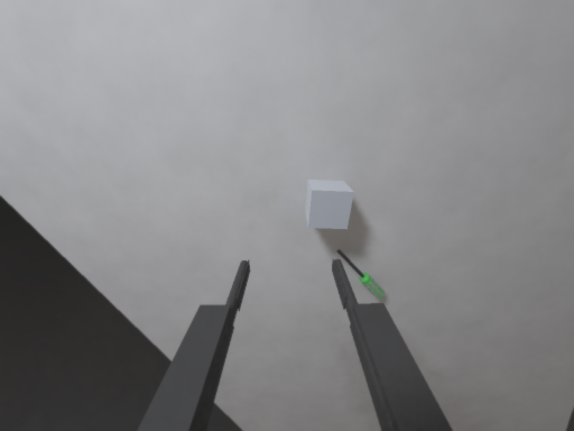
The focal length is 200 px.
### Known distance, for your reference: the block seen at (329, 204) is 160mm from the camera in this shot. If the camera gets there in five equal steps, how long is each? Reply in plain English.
That would be 32mm.

